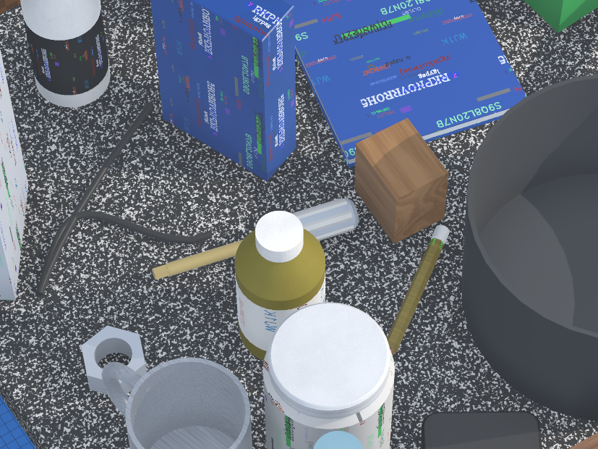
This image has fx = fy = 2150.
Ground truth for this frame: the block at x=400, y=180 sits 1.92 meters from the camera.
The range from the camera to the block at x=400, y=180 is 1.92 meters.
